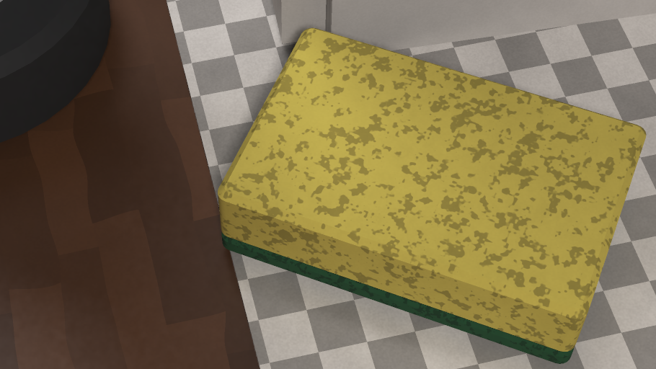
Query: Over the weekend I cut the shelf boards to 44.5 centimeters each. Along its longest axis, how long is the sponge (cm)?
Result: 10.3
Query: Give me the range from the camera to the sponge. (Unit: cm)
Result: 34.7
